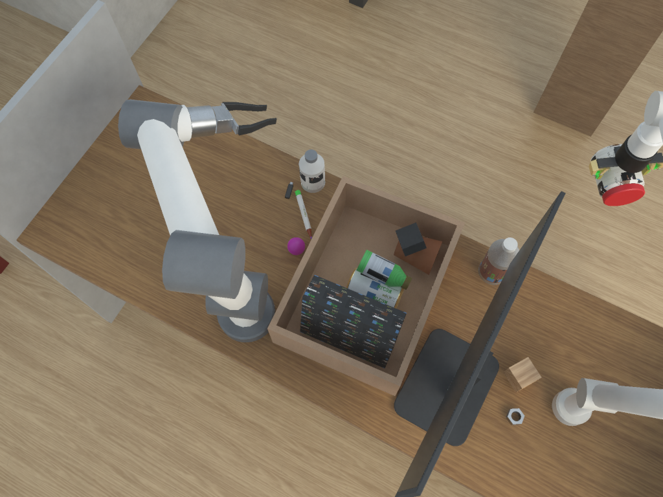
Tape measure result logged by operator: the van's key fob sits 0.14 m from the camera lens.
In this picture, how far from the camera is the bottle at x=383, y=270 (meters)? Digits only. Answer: 1.36
